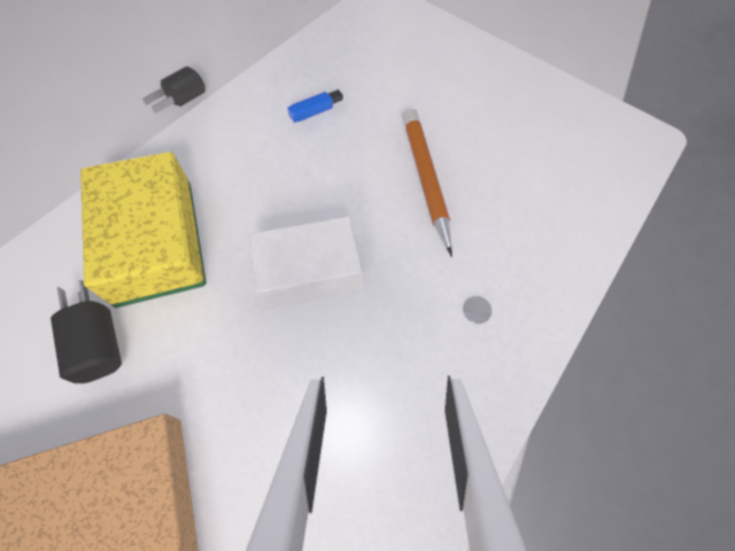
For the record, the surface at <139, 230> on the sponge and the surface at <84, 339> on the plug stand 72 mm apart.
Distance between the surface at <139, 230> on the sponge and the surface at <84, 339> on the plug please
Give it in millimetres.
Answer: 72 mm.
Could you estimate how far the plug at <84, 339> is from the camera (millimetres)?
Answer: Approximately 265 mm.
